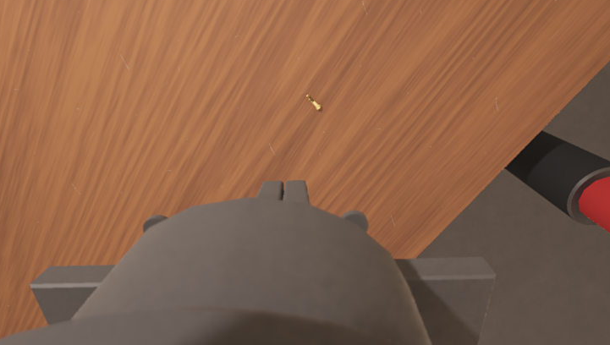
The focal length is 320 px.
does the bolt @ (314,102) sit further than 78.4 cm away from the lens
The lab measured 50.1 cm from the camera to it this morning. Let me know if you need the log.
no
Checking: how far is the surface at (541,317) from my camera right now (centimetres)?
approximately 216.7 cm
